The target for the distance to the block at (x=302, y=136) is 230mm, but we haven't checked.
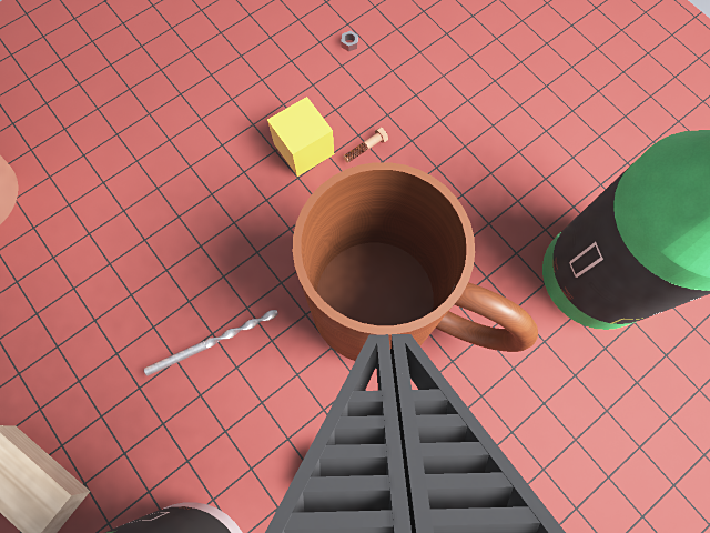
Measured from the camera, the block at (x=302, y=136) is 269mm away.
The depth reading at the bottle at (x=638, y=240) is 187mm.
